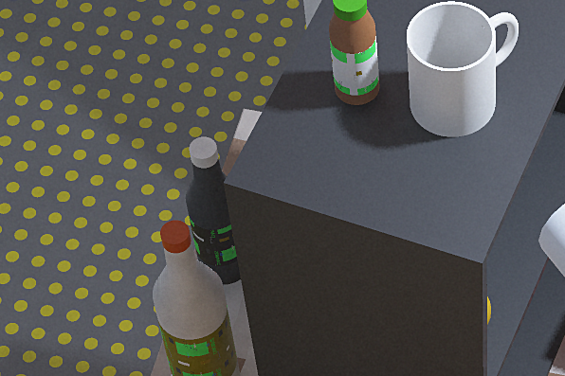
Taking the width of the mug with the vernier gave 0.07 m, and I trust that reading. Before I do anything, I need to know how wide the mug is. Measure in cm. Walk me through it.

Physical span ≈ 7.0 cm (given)
Answer: 7.0 cm
